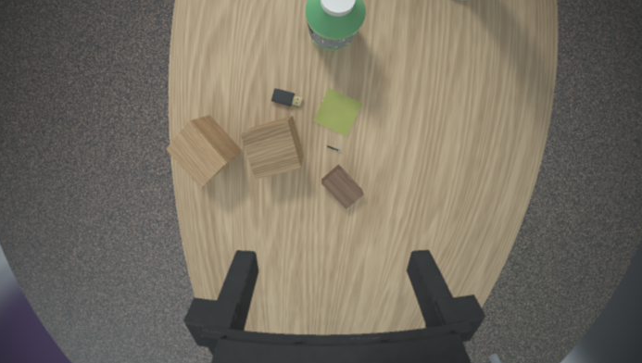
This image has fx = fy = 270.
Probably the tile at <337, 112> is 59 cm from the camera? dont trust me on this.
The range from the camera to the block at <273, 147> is 31.2 cm.
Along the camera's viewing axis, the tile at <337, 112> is 35.4 cm out.
